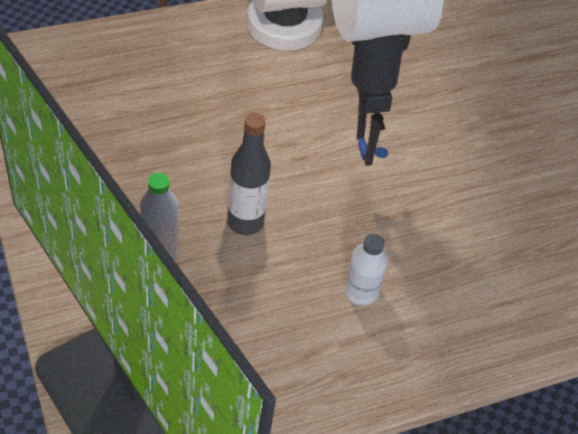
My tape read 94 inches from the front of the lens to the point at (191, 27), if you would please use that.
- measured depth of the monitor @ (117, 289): 57 inches.
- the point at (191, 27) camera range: 94 inches.
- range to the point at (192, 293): 47 inches.
